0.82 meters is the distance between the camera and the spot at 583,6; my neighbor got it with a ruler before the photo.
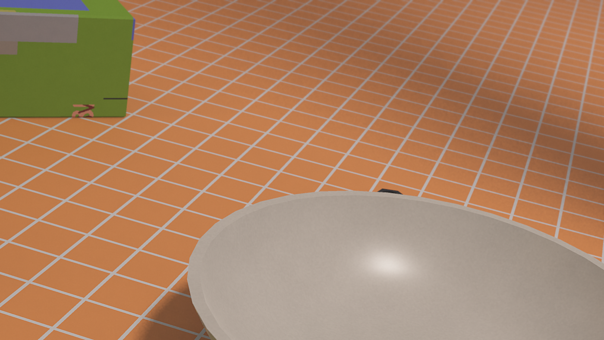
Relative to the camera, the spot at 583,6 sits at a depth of 0.82 meters.
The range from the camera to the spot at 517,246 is 0.33 meters.
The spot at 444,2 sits 0.75 meters from the camera.
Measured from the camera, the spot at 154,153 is 0.42 meters away.
